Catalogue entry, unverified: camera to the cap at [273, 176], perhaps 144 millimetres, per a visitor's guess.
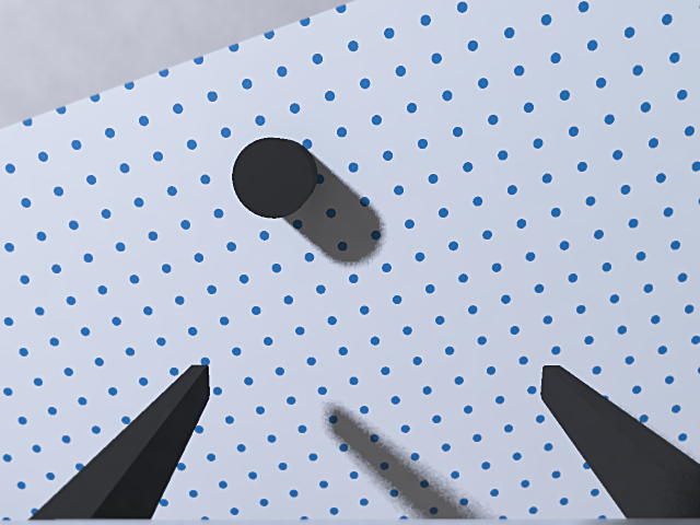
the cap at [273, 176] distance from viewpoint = 165 millimetres
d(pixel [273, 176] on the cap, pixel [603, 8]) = 123 millimetres
